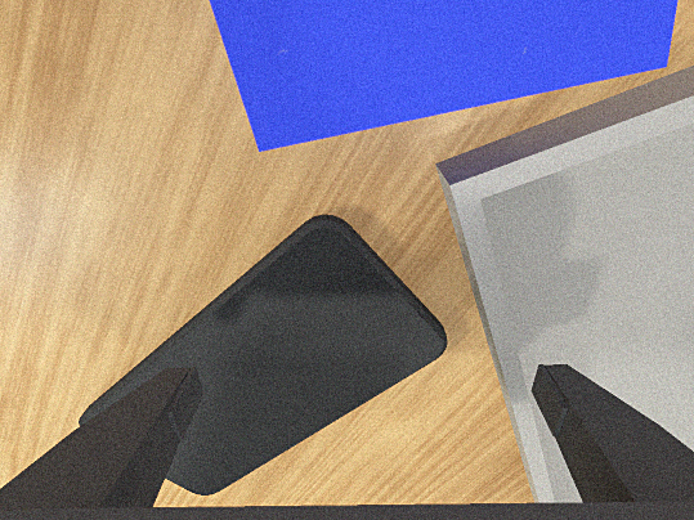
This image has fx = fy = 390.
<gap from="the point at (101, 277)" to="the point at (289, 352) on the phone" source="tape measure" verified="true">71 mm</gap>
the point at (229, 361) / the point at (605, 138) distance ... 139 mm
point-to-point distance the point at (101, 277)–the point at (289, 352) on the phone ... 71 mm
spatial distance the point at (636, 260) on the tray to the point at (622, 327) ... 29 mm
